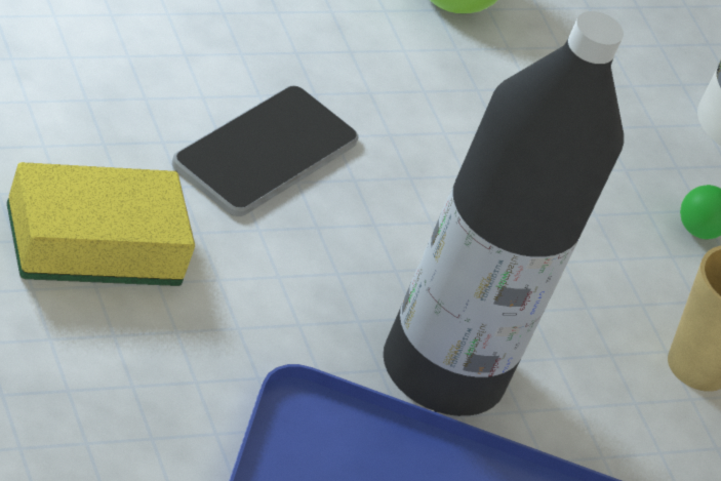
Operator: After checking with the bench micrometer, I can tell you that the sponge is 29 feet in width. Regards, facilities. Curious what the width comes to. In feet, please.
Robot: I think there's been a mix-up: it looks like 0.3 feet, not 29 feet.
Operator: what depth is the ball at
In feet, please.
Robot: ~7.1 feet
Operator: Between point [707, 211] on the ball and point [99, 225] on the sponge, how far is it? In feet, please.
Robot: ~1.5 feet
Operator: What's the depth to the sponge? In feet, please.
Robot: ~6.5 feet
